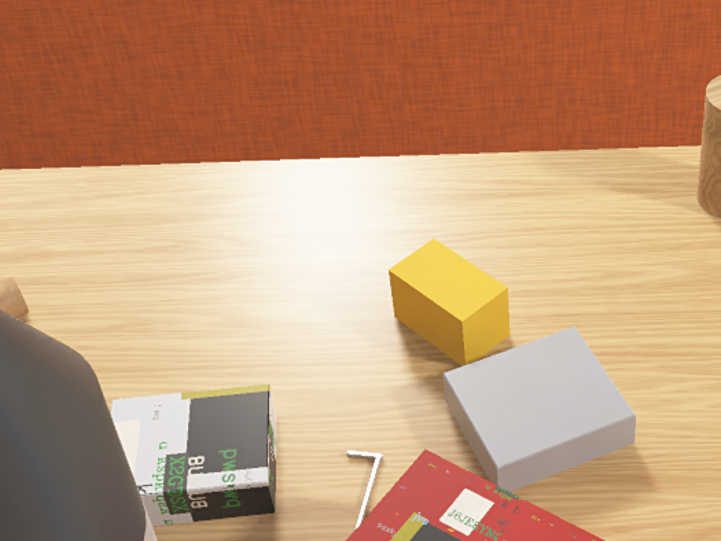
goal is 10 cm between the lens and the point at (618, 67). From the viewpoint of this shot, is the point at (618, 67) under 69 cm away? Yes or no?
no
